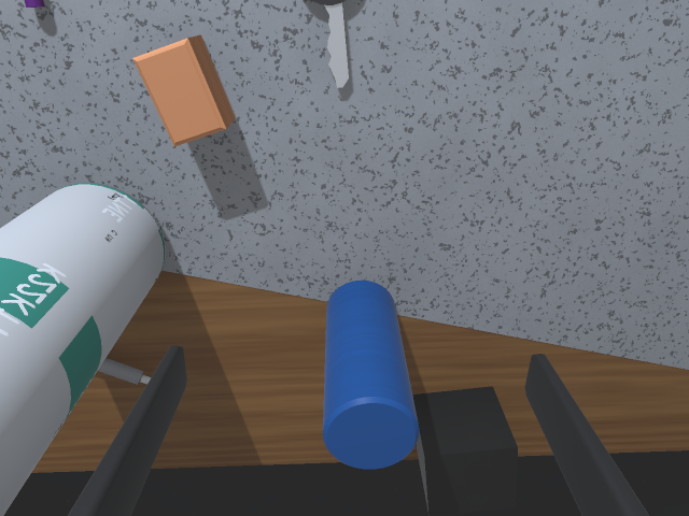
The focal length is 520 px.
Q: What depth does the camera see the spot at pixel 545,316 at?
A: About 0.241 m
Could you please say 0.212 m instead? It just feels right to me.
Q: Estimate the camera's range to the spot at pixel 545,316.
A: About 0.241 m
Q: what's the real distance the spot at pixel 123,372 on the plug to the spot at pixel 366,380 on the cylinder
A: About 0.135 m
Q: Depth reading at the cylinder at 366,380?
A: About 0.169 m
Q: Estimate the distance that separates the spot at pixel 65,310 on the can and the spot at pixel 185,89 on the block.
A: About 0.08 m
